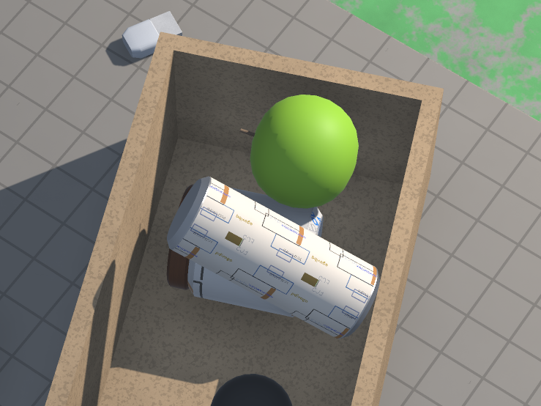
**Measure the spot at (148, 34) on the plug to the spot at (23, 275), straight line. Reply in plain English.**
A string stretched from the spot at (148, 34) on the plug to the spot at (23, 275) would measure 0.21 m.

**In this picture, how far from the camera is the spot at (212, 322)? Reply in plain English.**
Relative to the camera, the spot at (212, 322) sits at a depth of 1.5 m.

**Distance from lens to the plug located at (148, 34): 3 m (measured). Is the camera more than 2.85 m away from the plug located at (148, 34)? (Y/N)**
Y

